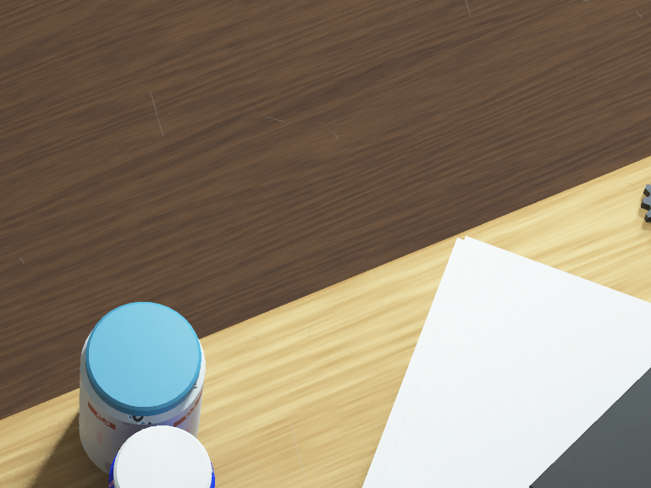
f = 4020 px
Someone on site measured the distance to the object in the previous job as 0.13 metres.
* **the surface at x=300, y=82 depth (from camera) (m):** 3.7
